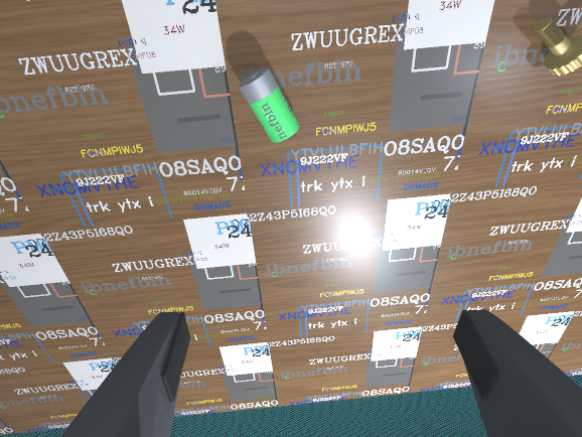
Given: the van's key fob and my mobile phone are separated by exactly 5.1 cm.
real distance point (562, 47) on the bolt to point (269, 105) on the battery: 21.6 cm.
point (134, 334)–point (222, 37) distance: 35 cm.
